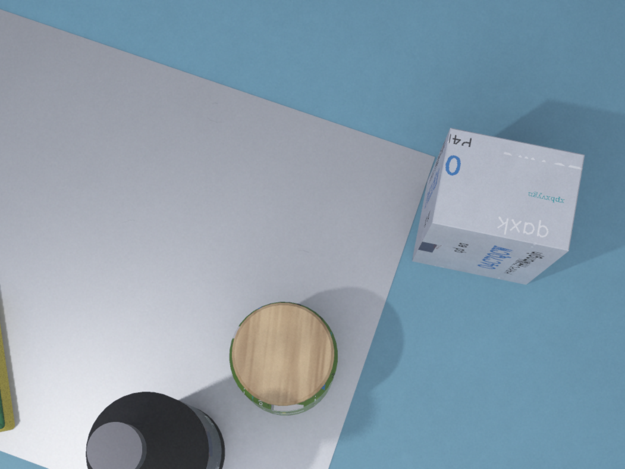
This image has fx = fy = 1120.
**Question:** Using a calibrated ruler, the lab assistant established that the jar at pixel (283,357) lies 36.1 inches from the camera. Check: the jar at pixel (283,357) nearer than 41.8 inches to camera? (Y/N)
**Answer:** Y

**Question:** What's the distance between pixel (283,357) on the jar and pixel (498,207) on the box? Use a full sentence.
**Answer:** From pixel (283,357) on the jar to pixel (498,207) on the box it is 8.4 inches.

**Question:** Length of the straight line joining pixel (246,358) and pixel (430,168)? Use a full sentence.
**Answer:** The distance from pixel (246,358) to pixel (430,168) is 11.5 inches.

